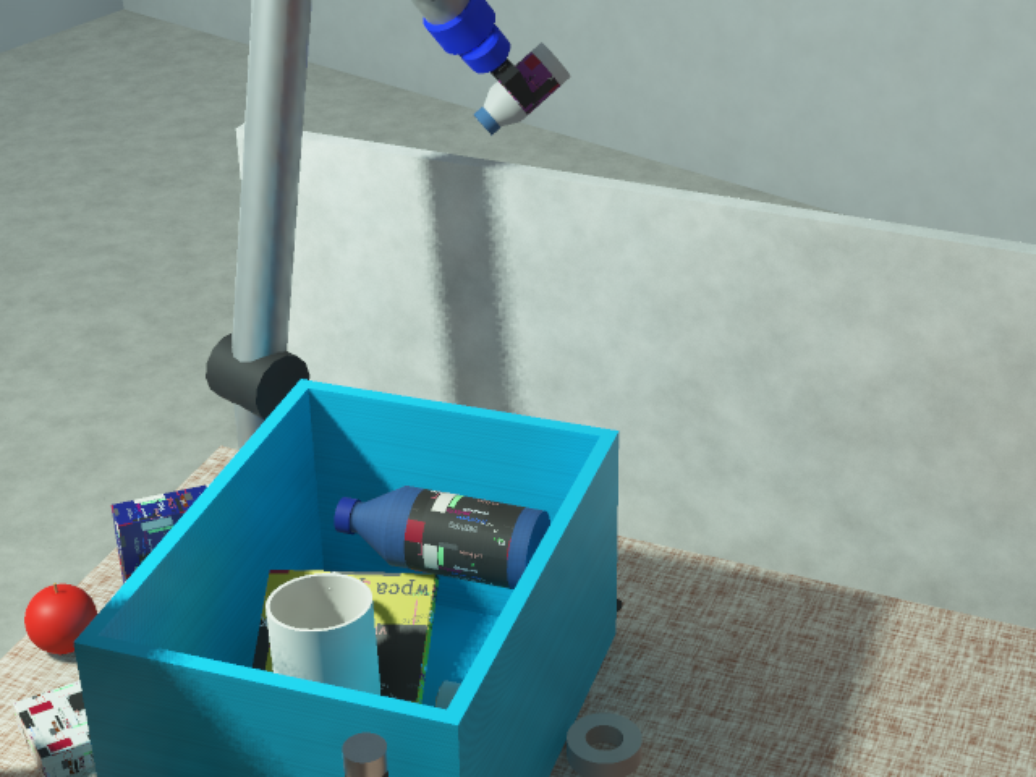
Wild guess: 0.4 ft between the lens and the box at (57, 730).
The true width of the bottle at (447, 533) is 0.2 ft.
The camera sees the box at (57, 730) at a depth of 5.1 ft.
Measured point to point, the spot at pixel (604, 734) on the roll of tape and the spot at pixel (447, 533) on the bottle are 0.8 ft apart.
